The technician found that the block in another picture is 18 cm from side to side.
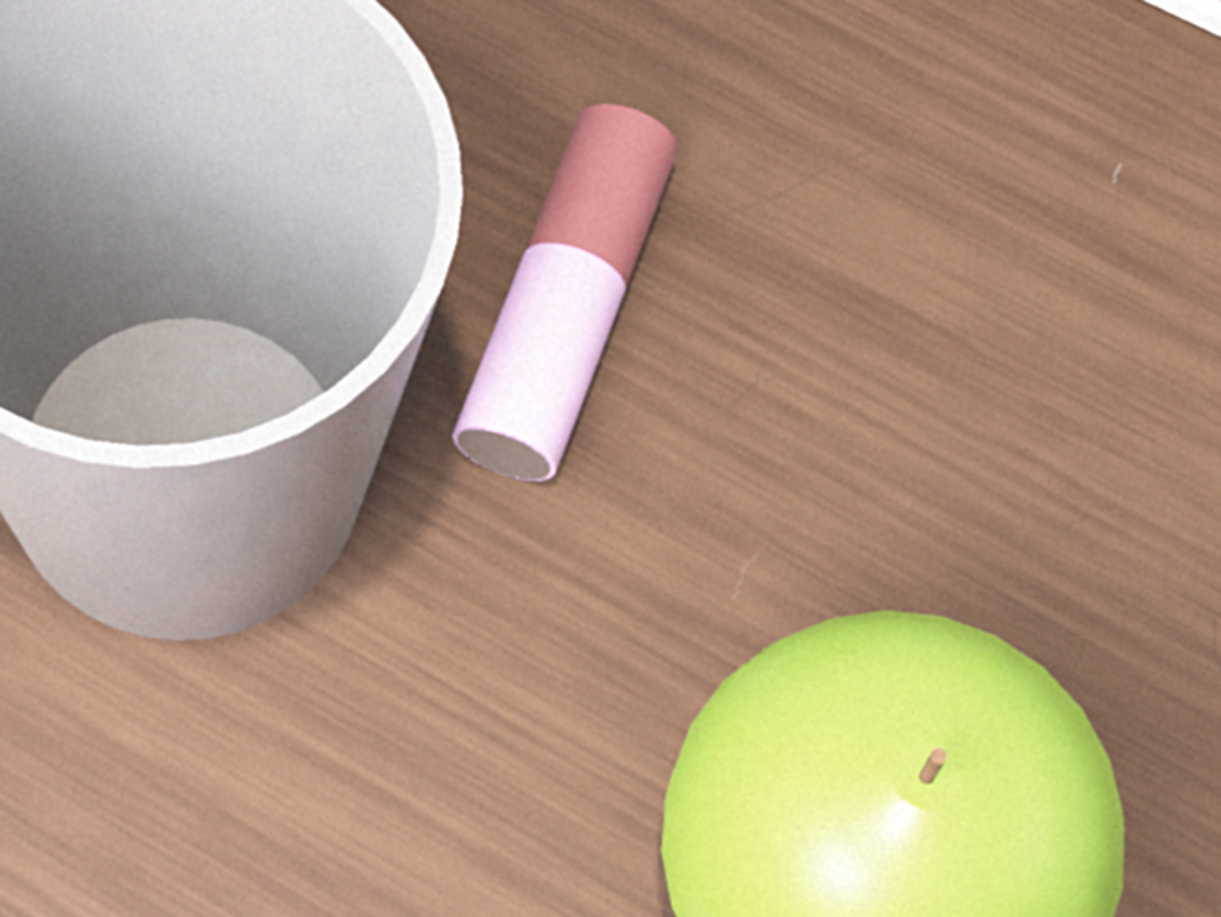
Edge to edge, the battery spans 1.8 cm.
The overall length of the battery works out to 6.7 cm.
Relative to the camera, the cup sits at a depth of 54.7 cm.
